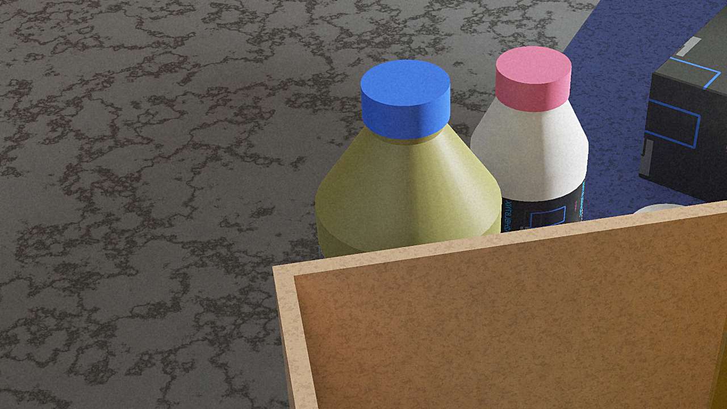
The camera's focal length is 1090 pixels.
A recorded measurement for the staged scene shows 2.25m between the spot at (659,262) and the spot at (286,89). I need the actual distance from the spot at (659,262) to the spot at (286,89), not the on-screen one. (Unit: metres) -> Measured point to point, the spot at (659,262) and the spot at (286,89) are 2.25m apart.
